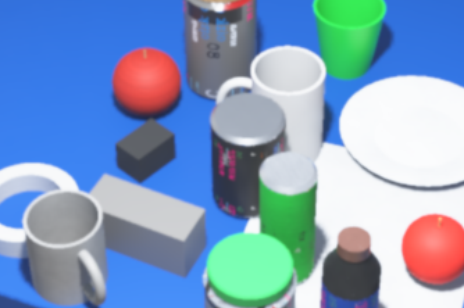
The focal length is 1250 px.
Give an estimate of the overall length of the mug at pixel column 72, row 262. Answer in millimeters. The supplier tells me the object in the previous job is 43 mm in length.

Approximately 107 mm

